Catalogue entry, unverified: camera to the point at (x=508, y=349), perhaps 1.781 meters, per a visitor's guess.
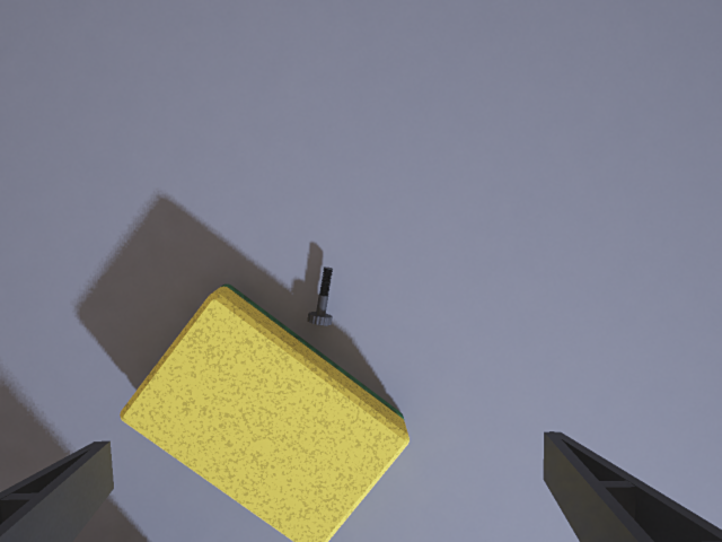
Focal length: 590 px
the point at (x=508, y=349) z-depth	0.24 meters
